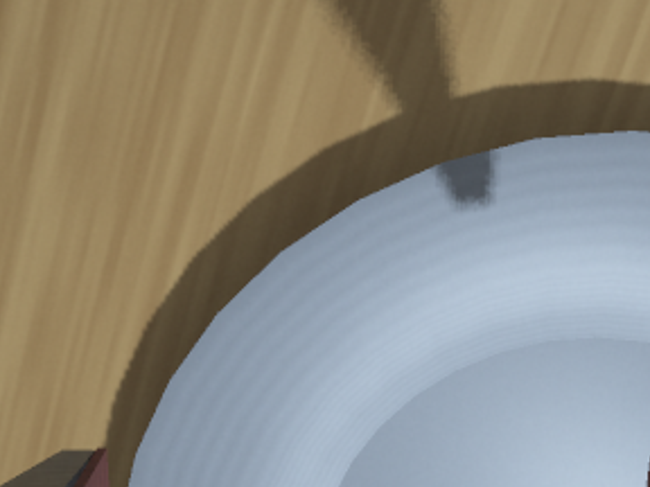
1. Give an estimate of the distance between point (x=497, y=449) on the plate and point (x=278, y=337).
70 millimeters
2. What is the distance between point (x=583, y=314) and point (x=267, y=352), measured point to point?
83 millimeters
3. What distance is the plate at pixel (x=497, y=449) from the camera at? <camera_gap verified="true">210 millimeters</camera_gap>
210 millimeters
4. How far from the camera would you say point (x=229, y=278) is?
205 millimeters
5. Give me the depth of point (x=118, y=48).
193 millimeters
